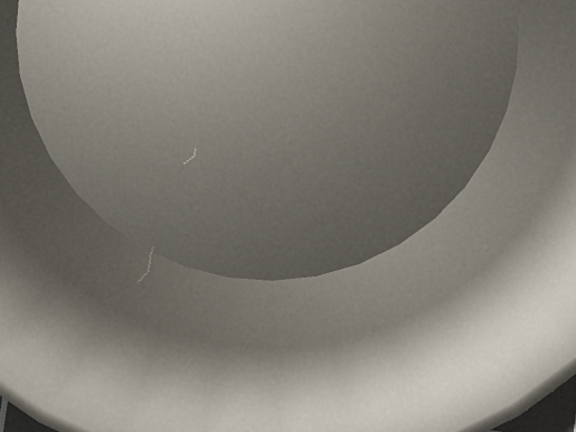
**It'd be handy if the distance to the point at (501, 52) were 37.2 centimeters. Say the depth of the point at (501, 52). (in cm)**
33.4cm

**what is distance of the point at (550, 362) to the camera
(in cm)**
31cm

